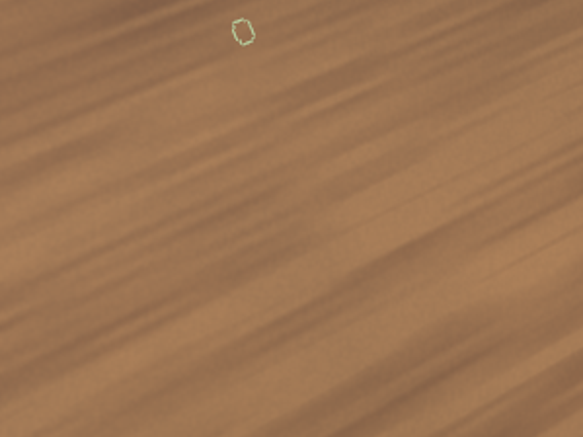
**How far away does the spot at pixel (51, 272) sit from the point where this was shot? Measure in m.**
0.107 meters

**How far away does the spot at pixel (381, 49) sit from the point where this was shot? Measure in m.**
0.122 meters

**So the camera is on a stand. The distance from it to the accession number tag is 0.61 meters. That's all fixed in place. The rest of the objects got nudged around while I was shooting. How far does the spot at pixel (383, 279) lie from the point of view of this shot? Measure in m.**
0.121 meters

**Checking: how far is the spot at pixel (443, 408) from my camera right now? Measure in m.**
0.122 meters

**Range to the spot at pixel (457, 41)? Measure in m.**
0.126 meters

